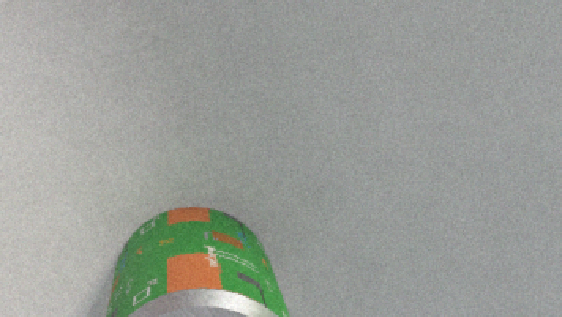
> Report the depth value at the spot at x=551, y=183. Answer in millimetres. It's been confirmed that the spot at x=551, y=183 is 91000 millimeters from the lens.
91000 millimeters can't be right. It looks like about 418 millimeters.
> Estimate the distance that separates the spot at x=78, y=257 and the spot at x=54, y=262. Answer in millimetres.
approx. 10 millimeters
